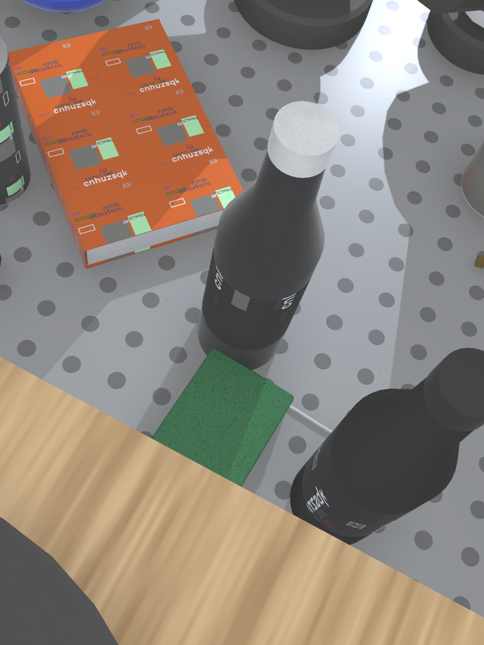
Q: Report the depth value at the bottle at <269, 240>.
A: 40.3 centimeters
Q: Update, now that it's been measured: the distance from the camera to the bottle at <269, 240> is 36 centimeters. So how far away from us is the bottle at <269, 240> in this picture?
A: 36 centimeters
